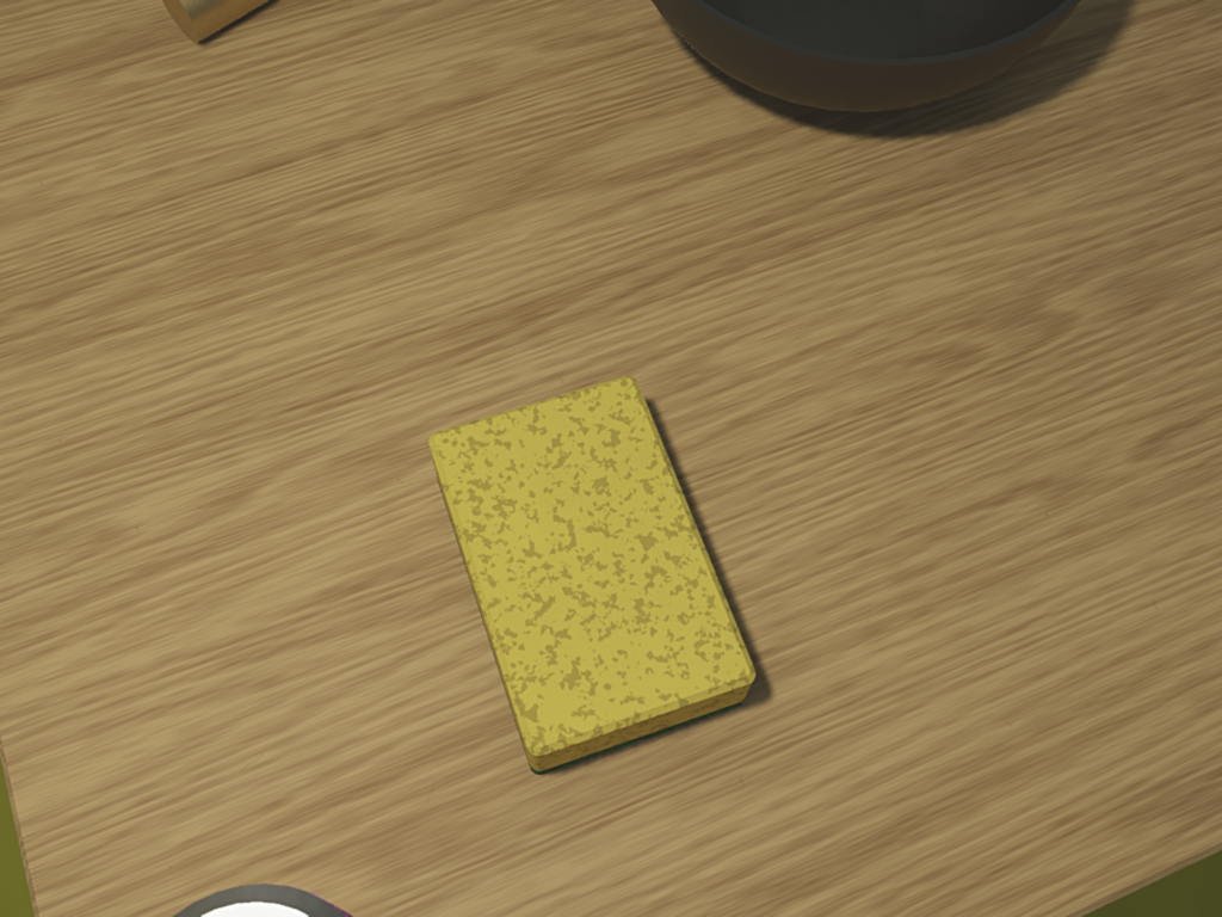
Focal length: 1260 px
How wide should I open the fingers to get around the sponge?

0.071 m

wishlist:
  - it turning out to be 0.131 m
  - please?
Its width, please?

0.071 m

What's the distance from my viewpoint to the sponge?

0.381 m

